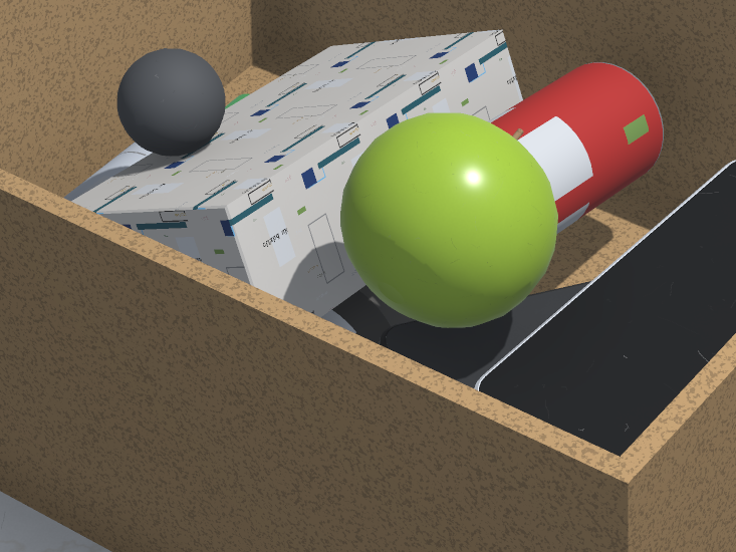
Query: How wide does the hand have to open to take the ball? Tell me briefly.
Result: Around 4.2cm across.
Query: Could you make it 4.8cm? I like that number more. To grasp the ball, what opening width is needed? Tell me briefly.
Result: Just about 4.2cm.
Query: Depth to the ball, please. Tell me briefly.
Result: Somewhere near 102.4cm.
